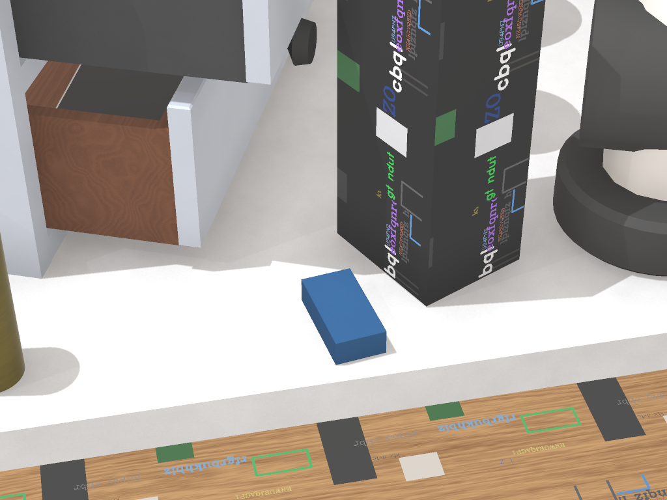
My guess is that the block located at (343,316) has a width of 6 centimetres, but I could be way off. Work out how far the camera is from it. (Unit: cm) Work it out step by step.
Actual span ≈ 3.0 cm
Opposite edges: (317, 329), (369, 302)
Span in pixels = √((369 - 317)² + (329 - 302)²) = 59 px
Focal length ≈ 1440 px
Depth = focal length × actual span / span in pixels = 1440 × 3.0 / 59 = 73.2 cm
